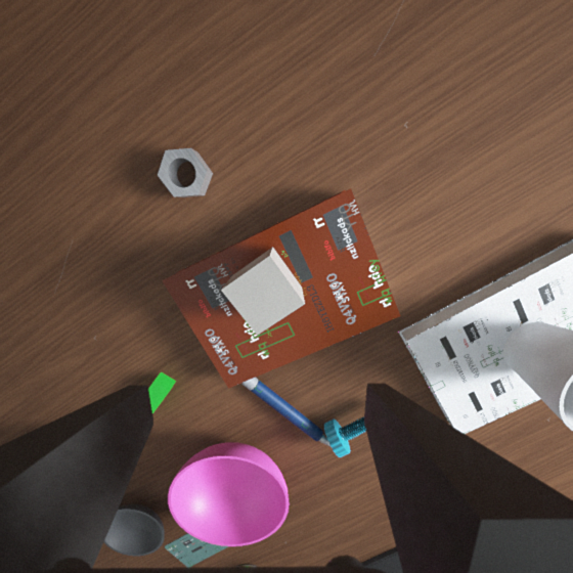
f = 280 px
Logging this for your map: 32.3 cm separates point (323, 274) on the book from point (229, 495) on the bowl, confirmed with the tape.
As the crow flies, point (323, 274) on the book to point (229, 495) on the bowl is 32.3 cm.
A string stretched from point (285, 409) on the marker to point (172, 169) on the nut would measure 27.9 cm.
